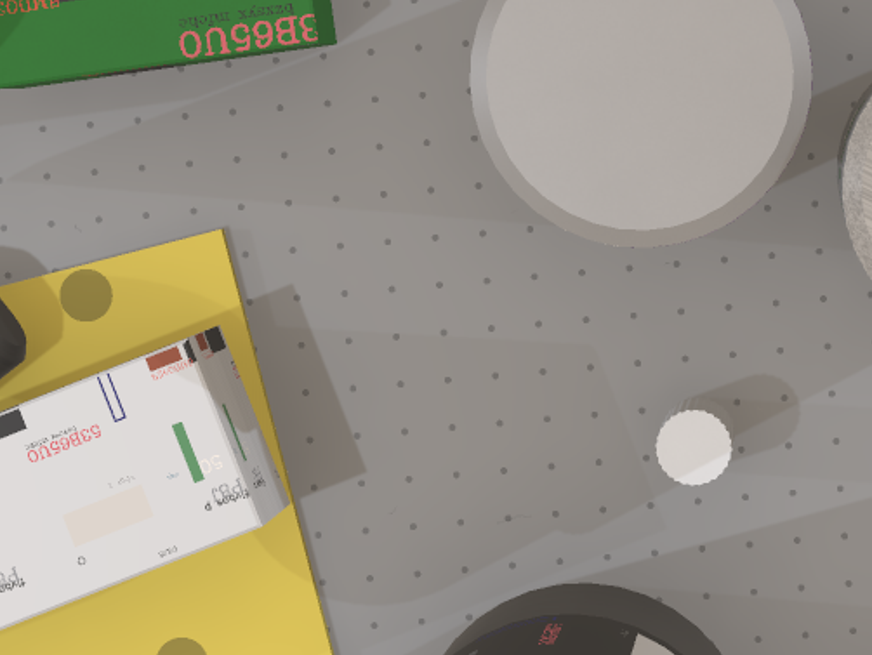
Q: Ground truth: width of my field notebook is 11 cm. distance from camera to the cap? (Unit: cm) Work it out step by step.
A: Physical size ≈ 1.8 cm
Edges: (661, 427), (730, 455)
Size in pixels = √((730 − 661)² + (455 − 427)²) = 74 px
Focal length ≈ 2660 px
Depth = focal length × physical size / size in pixels = 2660 × 1.8 / 74 = 64.7 cm
